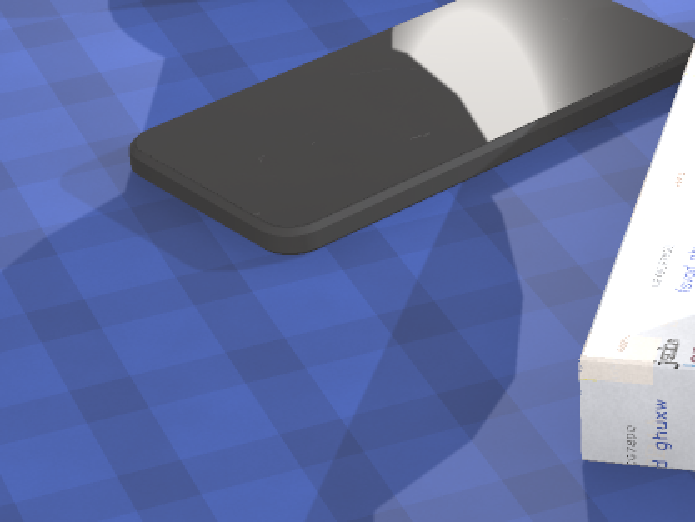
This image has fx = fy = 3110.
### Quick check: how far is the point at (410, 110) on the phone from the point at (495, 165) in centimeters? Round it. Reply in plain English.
They're about 3 cm apart.

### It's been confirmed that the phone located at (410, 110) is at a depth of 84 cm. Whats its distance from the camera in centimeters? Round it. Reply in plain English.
The depth is 84 cm.

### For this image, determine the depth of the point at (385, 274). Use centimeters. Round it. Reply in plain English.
78 cm from the camera.

